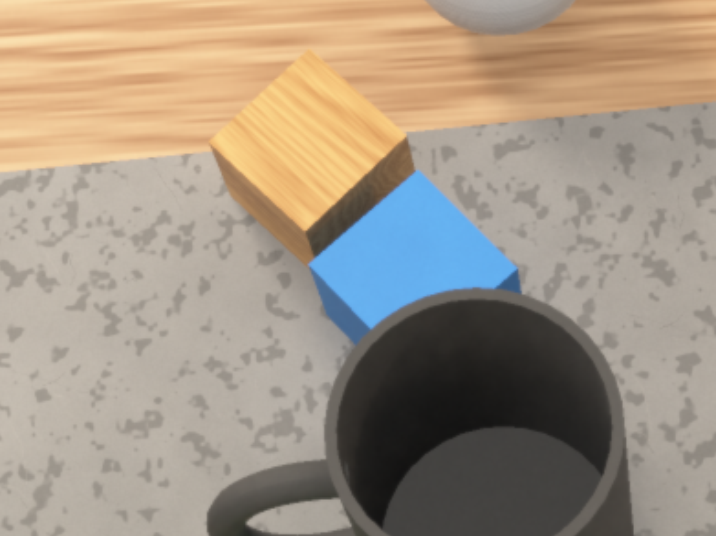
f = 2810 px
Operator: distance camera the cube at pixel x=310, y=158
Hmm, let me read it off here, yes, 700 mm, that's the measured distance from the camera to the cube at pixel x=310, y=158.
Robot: 700 mm.
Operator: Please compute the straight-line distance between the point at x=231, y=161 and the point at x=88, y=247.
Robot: It comes to 56 mm.
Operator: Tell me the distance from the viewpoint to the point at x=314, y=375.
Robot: 717 mm.
